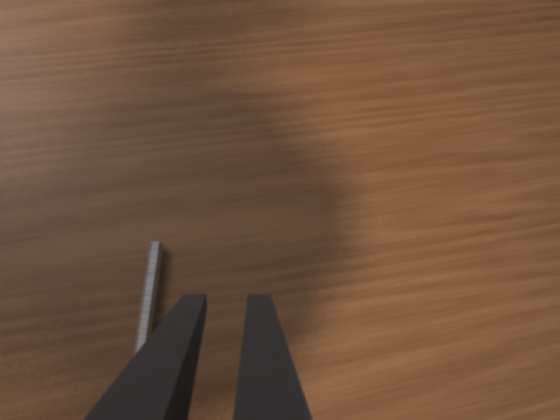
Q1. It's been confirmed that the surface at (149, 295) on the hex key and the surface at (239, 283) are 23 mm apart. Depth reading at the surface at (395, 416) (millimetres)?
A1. The depth is 119 mm.

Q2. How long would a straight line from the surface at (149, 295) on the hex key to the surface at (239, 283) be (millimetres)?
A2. No need to estimate: it's 23 mm.

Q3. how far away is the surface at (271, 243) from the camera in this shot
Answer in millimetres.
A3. Depth: 132 mm.

